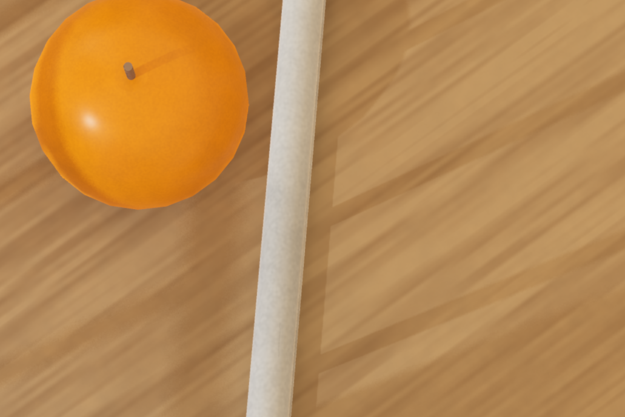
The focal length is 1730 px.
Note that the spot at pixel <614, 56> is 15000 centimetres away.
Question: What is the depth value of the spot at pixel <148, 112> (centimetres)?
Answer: 48.5 centimetres.

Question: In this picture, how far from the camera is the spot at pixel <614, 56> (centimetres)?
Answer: That 15000 centimetres doesn't fit this picture. I'd estimate 55 centimetres.

